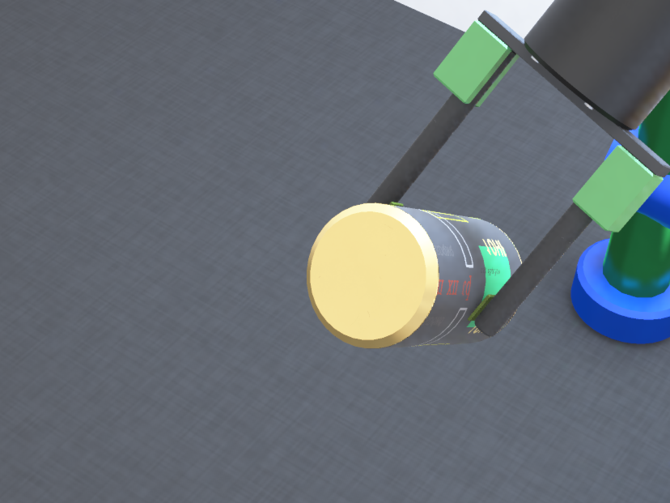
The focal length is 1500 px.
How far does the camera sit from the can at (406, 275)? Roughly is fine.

Maybe 67 cm.

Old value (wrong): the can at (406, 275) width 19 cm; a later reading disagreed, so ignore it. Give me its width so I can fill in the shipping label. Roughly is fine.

That'd be about 6 cm.

